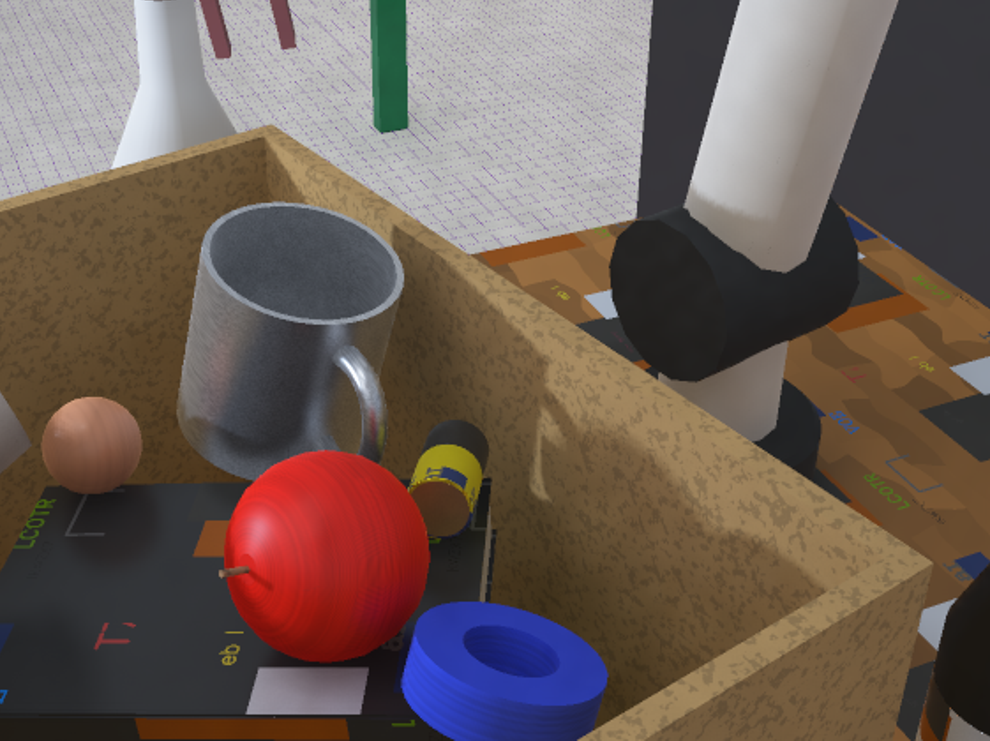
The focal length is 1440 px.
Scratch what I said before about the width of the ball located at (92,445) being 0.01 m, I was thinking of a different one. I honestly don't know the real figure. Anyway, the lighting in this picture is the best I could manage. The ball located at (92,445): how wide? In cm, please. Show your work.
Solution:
Depth: about 57.8 cm
Edge pixels: (43, 445), (140, 445)
Size in the image = 140 - 43 = 97 px
Real size = depth * size in the image / focal length = 57.8 * 97 / 1440 = 3.9 cm
